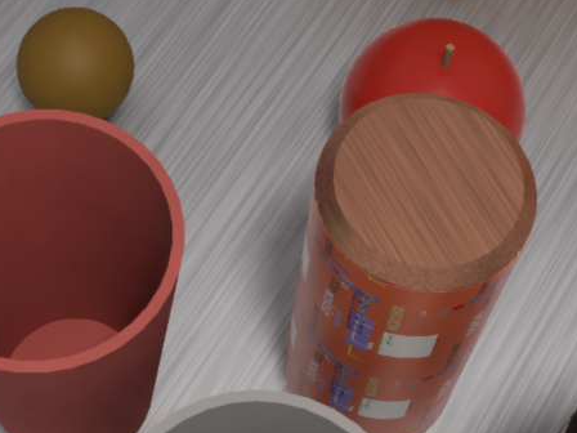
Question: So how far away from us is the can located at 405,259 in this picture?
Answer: about 32.8 cm

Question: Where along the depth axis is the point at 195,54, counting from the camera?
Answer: about 50.7 cm

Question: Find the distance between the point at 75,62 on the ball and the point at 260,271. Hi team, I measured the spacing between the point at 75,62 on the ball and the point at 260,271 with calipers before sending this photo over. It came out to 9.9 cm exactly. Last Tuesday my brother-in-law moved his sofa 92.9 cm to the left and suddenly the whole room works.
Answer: 9.9 cm

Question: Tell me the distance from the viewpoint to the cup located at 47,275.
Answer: about 46.4 cm

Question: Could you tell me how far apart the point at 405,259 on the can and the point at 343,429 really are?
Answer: about 5.8 cm

